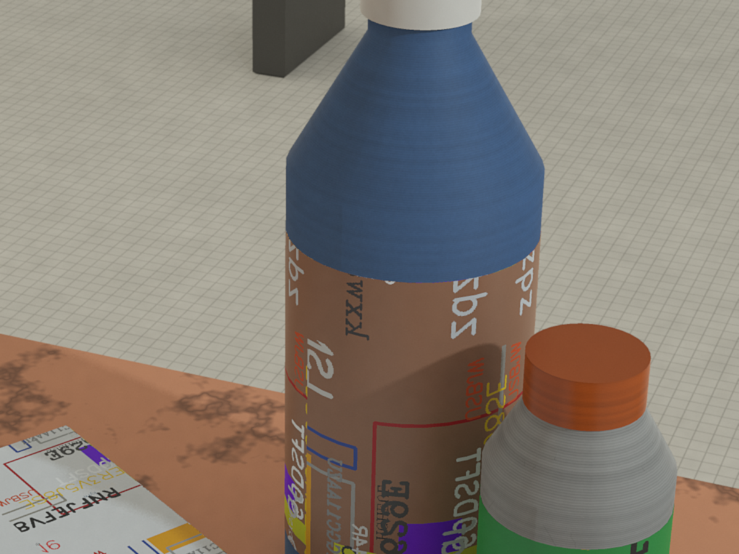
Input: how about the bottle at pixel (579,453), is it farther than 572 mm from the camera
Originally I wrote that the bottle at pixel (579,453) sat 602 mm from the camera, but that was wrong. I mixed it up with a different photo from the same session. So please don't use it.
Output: No
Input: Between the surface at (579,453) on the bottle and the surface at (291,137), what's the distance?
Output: My estimate is 2328 mm.
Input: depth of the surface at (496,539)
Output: Approximately 485 mm.
